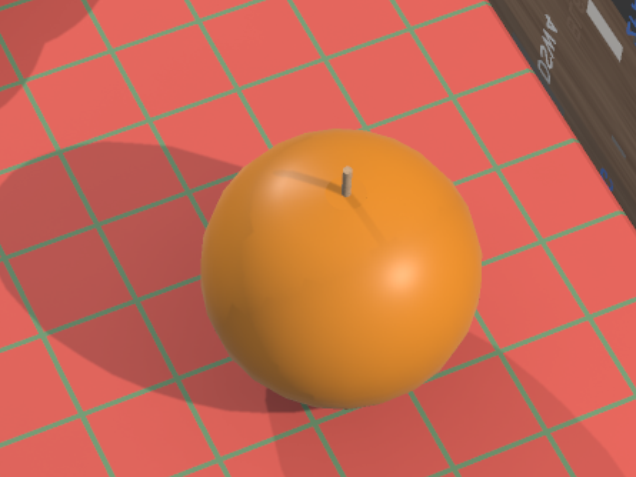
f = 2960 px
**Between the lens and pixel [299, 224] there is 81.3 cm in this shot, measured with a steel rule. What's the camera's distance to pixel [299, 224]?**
81.3 cm

